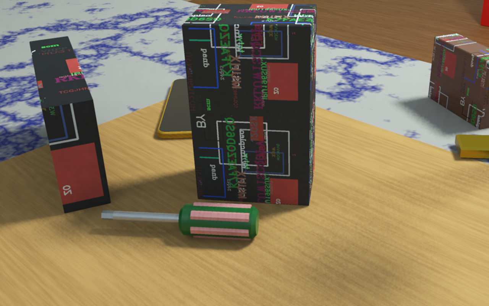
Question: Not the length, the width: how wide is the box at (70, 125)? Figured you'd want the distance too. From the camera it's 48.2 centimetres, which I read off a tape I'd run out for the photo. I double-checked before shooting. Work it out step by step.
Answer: Depth = 48.2 cm, as given
Edge pixels: (46, 127), (96, 116)
Size in pixels = √((96 - 46)² + (127 - 116)²) = 51 px
Focal length ≈ 600 px
True size = depth × size in pixels / focal length = 48.2 × 51 / 600 = 4.1 cm
